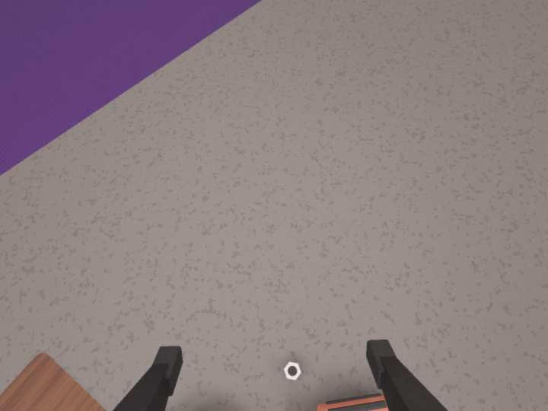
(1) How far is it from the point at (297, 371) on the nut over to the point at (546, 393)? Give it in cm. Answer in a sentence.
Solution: In the real scene, the point at (297, 371) on the nut and the point at (546, 393) are separated by 26 cm, point to point.
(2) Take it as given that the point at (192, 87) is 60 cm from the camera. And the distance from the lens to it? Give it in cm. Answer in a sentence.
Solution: Seen from the camera, the point at (192, 87) lies at a depth of 60 cm.
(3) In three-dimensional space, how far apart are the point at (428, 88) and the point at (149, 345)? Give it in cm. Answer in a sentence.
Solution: The segment joining the point at (428, 88) and the point at (149, 345) has a length of 56 cm.
